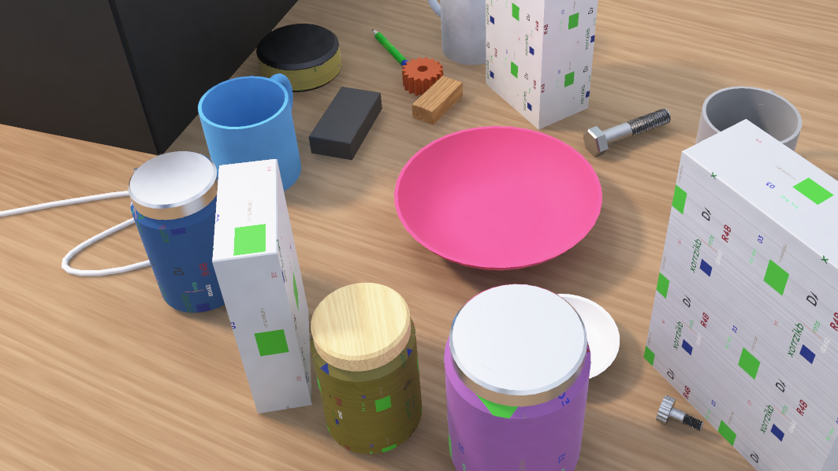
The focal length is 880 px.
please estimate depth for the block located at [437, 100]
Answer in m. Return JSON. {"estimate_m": 0.873}
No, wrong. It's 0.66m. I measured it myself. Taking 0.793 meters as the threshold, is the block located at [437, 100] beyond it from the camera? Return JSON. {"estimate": false}
